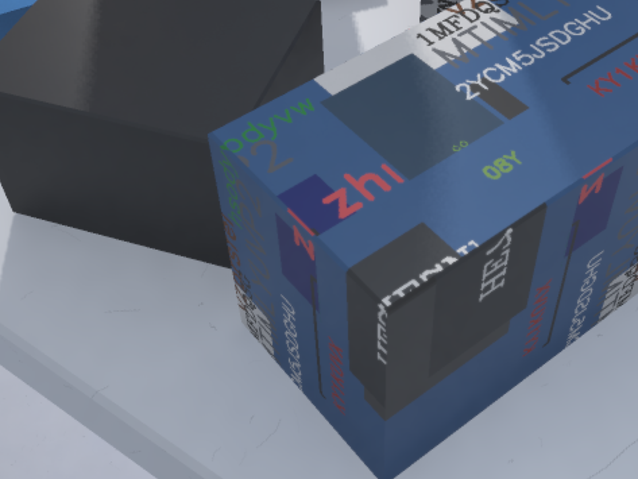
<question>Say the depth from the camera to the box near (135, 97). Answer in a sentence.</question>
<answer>I'd estimate 24.7cm.</answer>
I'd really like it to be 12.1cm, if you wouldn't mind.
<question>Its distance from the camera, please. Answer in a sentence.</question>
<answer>It's roughly 24.7cm from the lens.</answer>
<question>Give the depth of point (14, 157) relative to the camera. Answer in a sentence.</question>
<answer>That's 27cm.</answer>
